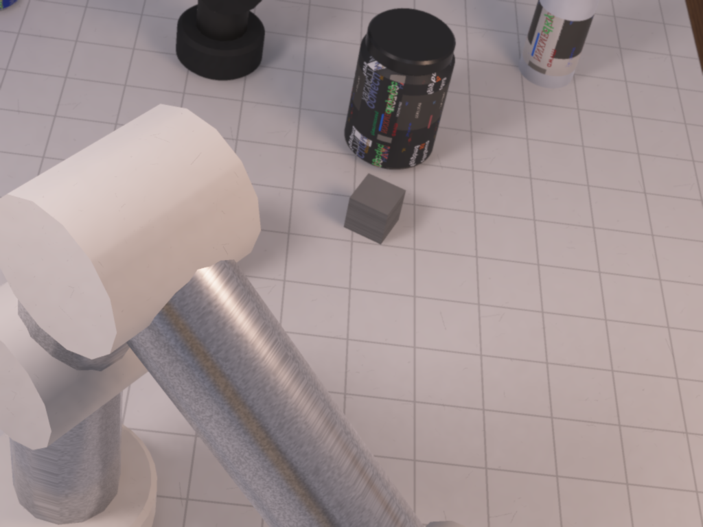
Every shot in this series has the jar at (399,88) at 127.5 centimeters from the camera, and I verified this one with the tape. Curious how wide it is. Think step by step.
Depth ≈ 127.5 cm, as given
Opposite edges: (354, 77), (445, 100)
Apparent span = √((445 - 354)² + (100 - 77)²) = 94 px
Focal length ≈ 1310 px
Real span = depth × apparent span / focal length = 127.5 × 94 / 1310 = 9.1 cm
